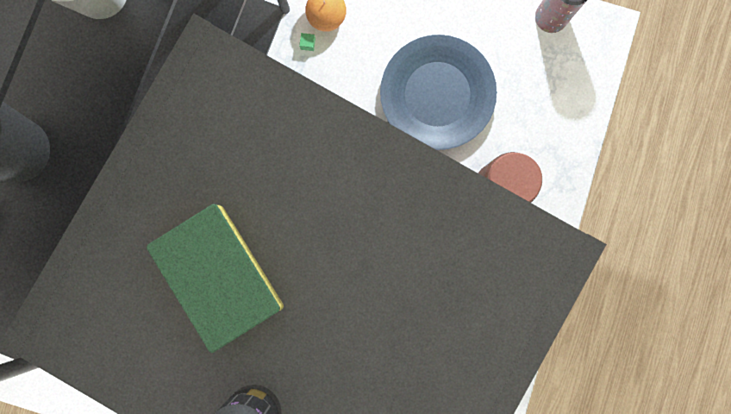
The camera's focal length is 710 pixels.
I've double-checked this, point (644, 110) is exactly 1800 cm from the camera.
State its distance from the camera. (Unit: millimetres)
That 1800 cm doesn't fit this picture. I'd estimate 1829 millimeters.
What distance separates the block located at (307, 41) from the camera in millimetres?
approx. 1094 millimeters
